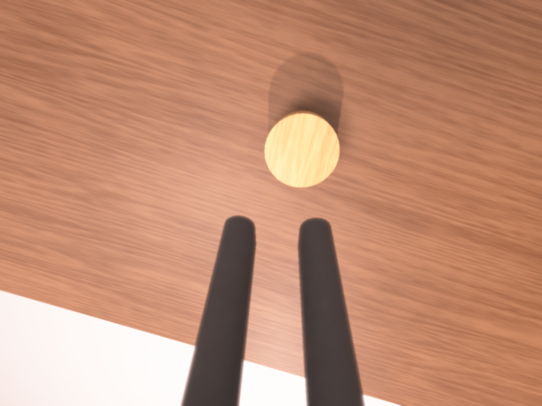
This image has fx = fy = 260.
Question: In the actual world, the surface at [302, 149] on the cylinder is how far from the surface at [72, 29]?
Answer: 19.9 cm.

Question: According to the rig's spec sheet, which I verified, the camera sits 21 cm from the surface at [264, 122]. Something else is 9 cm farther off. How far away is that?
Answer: 30 cm.

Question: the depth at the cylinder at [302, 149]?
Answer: 19.3 cm.

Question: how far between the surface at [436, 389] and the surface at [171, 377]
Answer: 150.9 cm.

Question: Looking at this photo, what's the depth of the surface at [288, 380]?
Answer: 132.6 cm.

